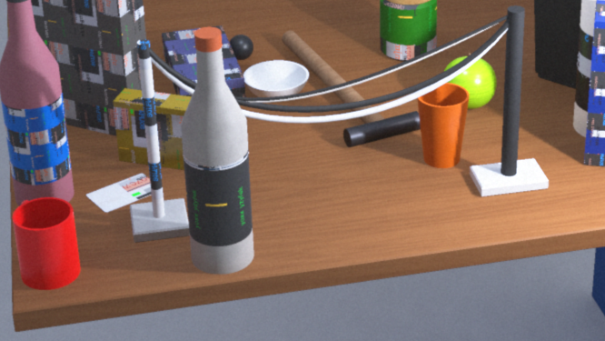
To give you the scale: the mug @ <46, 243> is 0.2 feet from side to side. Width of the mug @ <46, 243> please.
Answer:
0.2 feet
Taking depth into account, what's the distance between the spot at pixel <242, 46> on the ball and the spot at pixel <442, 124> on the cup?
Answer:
1.3 feet
